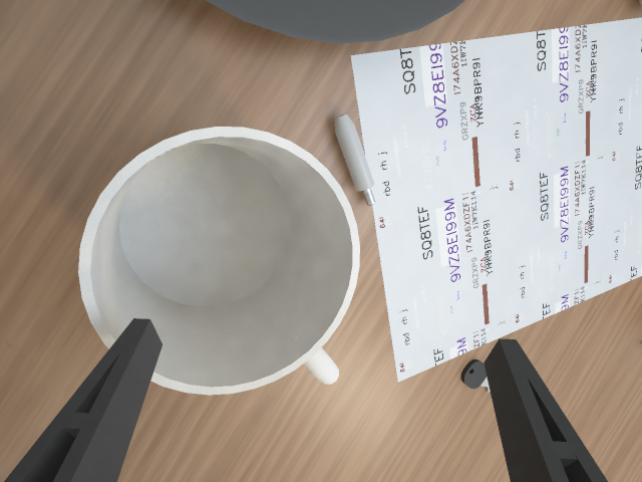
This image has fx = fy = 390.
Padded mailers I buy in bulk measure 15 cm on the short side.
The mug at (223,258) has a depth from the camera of 21 cm.
